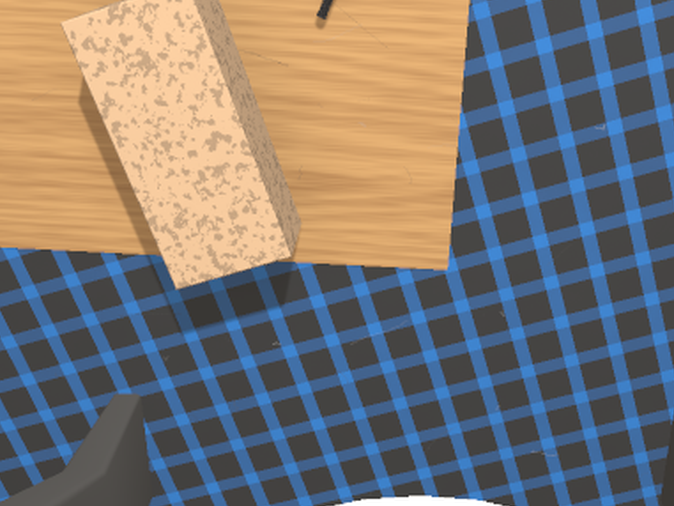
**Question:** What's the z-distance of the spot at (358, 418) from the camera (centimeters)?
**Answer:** Measured from the camera, the spot at (358, 418) is 49.8 centimeters away.

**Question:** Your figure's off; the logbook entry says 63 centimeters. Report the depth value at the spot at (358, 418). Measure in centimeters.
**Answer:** The spot at (358, 418) has a depth from the camera of 63 centimeters.

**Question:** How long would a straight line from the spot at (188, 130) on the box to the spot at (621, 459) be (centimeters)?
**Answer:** Taking depth into account, the spot at (188, 130) on the box and the spot at (621, 459) are 38.3 centimeters apart.

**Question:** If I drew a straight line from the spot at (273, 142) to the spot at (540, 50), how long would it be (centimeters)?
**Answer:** The distance from the spot at (273, 142) to the spot at (540, 50) is 17.3 centimeters.

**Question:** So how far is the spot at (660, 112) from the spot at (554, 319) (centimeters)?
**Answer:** The vector from the spot at (660, 112) to the spot at (554, 319) has a length of 15.2 centimeters.

